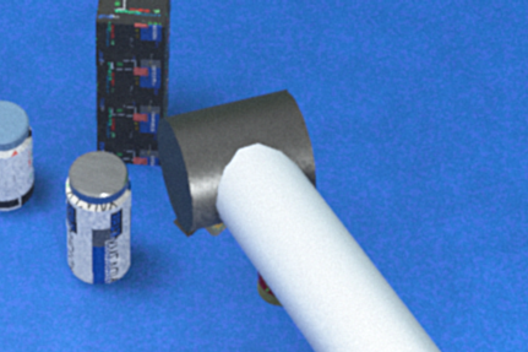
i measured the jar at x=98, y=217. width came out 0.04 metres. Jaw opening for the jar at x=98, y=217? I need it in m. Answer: 0.04 metres
